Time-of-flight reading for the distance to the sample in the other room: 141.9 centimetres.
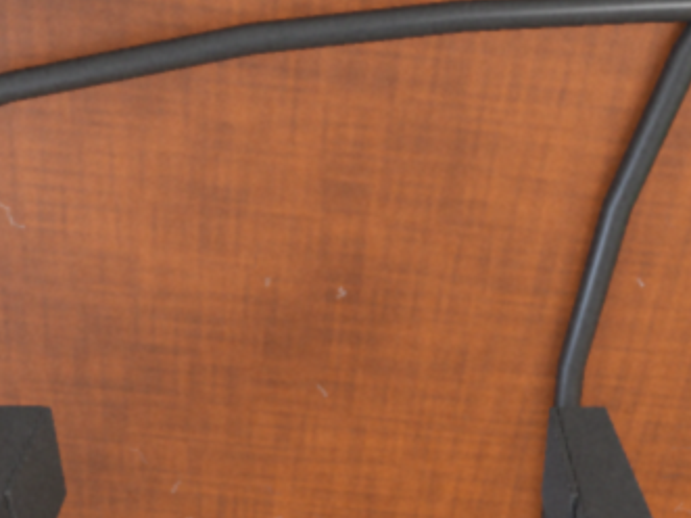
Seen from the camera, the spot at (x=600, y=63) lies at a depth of 20.2 centimetres.
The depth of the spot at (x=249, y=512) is 25.9 centimetres.
